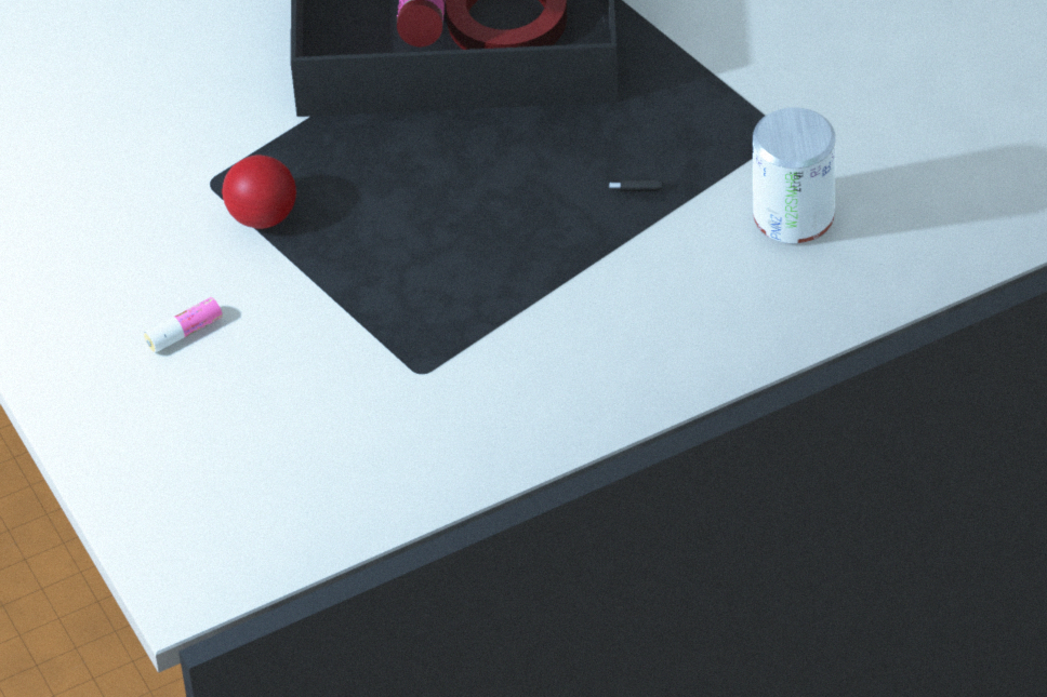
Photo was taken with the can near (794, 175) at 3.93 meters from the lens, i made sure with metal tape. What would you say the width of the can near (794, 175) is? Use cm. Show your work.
Distance = 393.0 cm, as given
Endpoints: (753, 175), (834, 175)
Apparent span = 834 − 753 = 81 px
Focal length ≈ 4460 px
True span = distance × apparent span ÷ focal length = 393.0 × 81 ÷ 4460 = 7.1 cm
